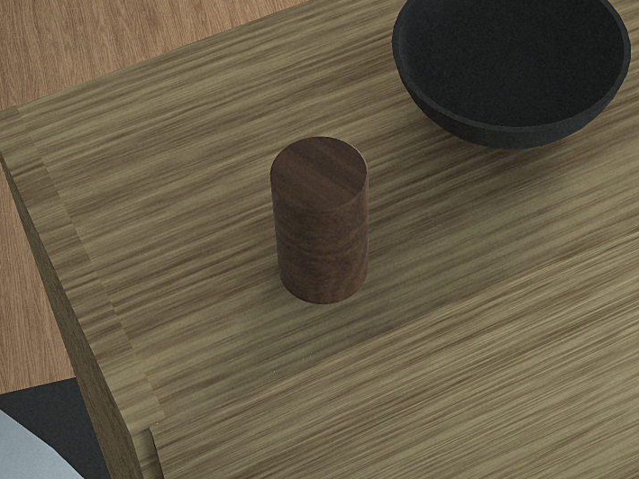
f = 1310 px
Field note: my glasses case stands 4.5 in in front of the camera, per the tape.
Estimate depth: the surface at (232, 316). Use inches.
21.7

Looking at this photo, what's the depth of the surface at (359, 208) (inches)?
20.2

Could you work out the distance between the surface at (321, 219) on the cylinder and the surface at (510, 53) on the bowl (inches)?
6.9

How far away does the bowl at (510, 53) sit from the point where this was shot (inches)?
24.9

